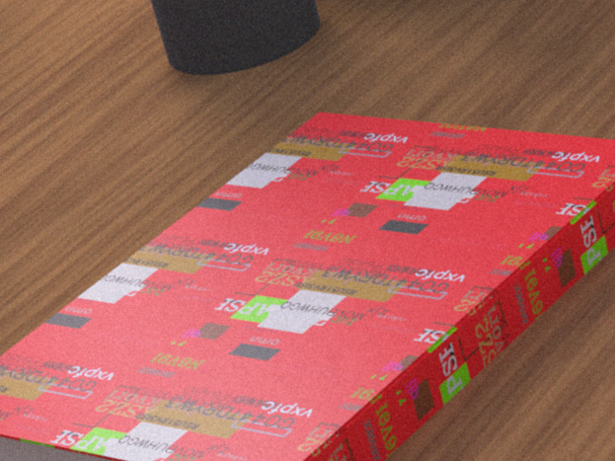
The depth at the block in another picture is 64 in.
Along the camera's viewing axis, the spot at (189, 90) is 39.8 in out.
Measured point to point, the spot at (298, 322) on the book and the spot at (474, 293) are 2 in apart.
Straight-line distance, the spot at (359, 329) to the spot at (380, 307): 0.5 in.
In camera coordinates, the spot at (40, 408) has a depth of 30.6 in.
